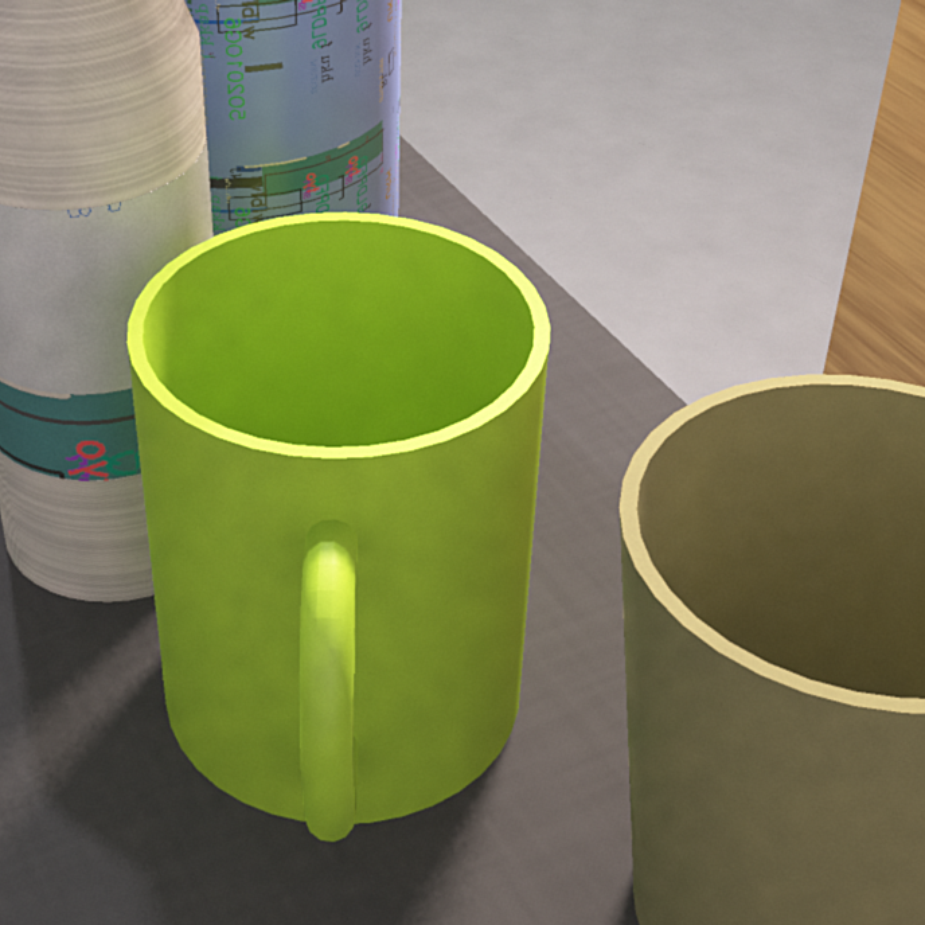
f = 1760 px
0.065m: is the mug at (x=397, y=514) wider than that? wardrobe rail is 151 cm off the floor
Yes
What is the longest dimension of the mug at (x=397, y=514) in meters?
About 0.134m
